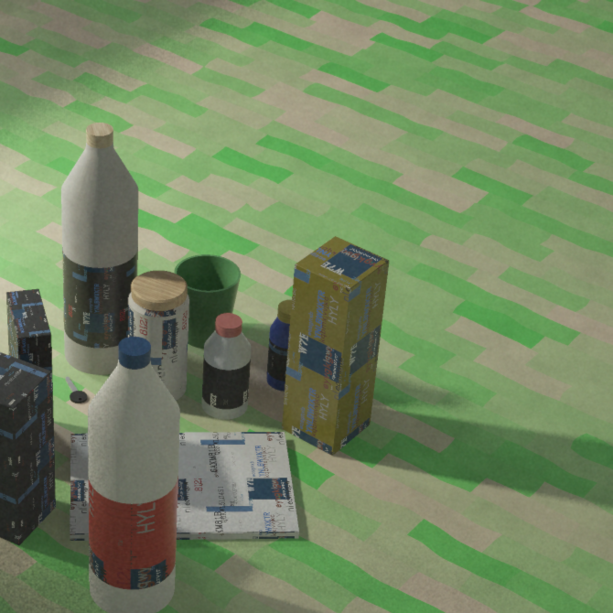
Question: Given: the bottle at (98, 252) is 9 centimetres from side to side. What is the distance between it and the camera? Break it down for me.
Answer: Physical size = 9.0 cm (as stated)
Edges: (62, 248), (137, 248)
Size in the image = 137 − 62 = 75 px
Focal length ≈ 1710 px
Depth = focal length × physical size / size in the image = 1710 × 9.0 / 75 = 205.2 cm
